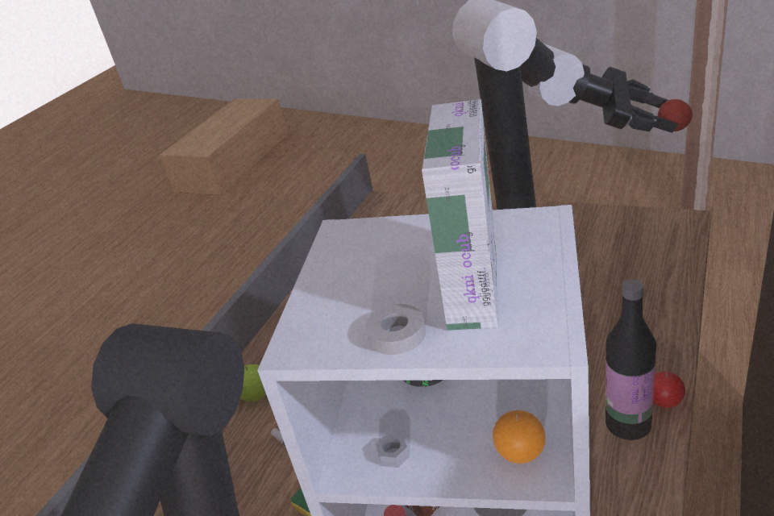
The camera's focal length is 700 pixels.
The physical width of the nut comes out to 0.039 meters.
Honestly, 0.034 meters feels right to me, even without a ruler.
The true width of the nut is 0.039 meters.
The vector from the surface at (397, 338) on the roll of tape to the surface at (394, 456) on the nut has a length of 0.225 meters.
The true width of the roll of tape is 0.064 meters.
